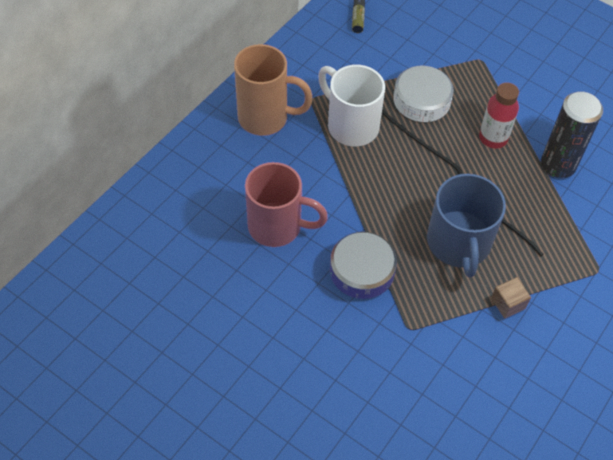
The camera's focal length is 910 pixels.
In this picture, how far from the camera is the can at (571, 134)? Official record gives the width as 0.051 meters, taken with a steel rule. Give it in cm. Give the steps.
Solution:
Actual span = 5.1 cm, as given
Endpoints: (553, 127), (588, 142)
Span in pixels = sqrt((588 - 553)**2 + (142 - 127)**2) = 38 px
Depth = focal length * actual span / span in pixels = 910 * 5.1 / 38 = 122.1 cm
